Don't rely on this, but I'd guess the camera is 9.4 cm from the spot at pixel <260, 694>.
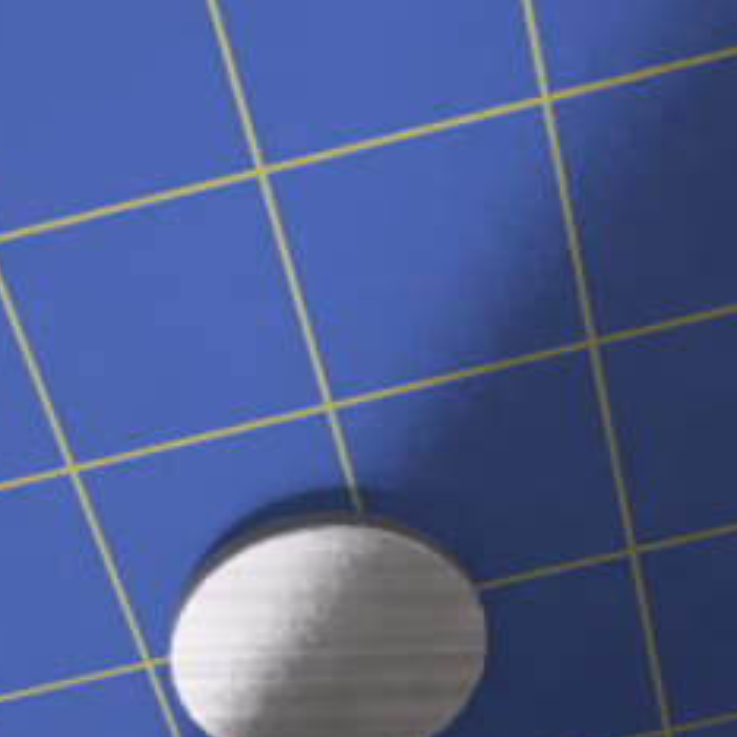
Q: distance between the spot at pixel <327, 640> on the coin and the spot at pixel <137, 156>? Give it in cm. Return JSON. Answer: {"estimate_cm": 3.9}
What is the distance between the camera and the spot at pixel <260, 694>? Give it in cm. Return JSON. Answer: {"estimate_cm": 11.7}
